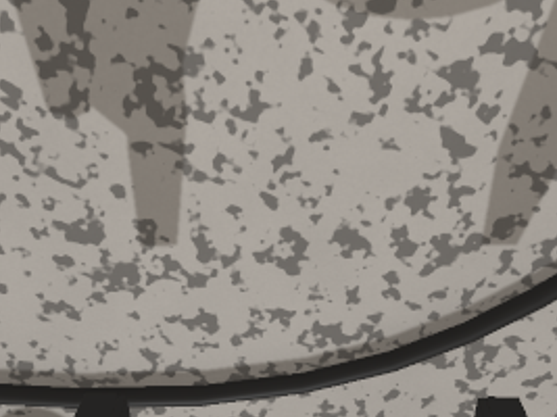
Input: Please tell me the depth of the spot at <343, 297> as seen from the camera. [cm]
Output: Around 15.3 cm.
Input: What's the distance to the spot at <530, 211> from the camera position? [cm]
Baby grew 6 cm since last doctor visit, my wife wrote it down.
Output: Around 14.2 cm.
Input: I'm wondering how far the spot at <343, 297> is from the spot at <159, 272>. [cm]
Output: Around 4.1 cm.
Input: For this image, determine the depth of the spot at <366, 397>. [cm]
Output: Around 16.7 cm.
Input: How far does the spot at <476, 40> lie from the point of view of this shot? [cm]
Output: Around 12.6 cm.
